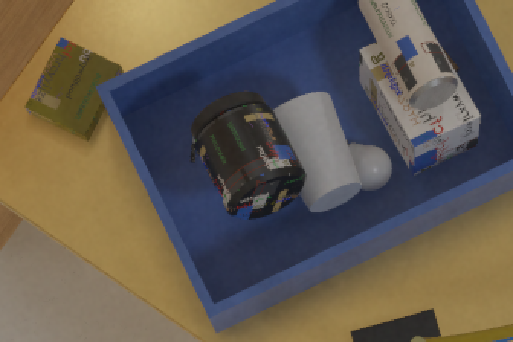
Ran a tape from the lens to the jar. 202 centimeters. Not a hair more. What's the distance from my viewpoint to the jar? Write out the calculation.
Depth = 202.0 cm (from the question)
So the depth is 202.0 cm.
